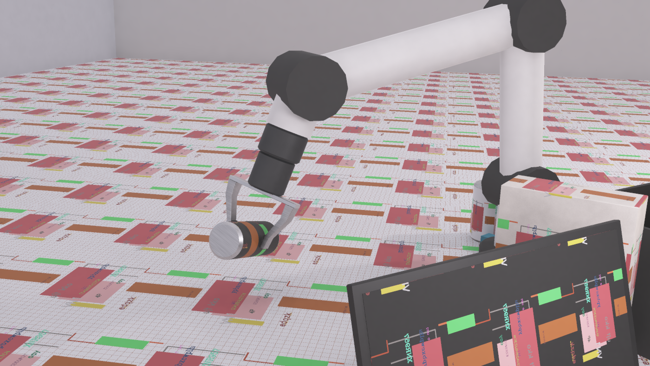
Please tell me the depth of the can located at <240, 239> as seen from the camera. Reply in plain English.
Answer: Approximately 95.5 cm.
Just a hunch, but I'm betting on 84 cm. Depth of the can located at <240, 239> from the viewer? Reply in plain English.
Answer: I'd estimate 95.5 cm.
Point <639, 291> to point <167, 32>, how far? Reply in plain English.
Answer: Estimated: 426.9 cm.
